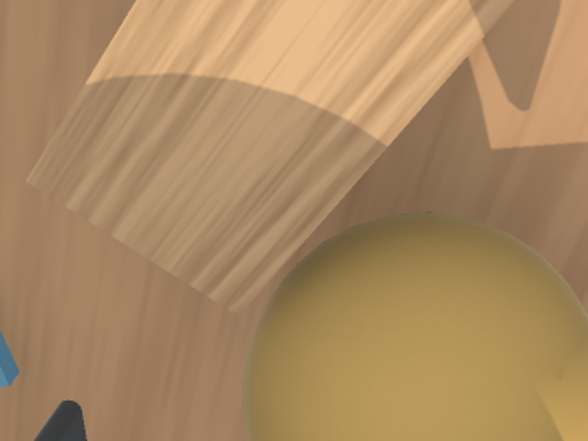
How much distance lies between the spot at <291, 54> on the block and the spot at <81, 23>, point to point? Roughly 5.1 cm
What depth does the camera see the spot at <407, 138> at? Roughly 12.6 cm
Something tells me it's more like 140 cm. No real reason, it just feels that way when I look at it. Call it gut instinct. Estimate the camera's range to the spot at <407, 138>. Roughly 12.6 cm
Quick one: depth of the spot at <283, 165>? Roughly 9.4 cm
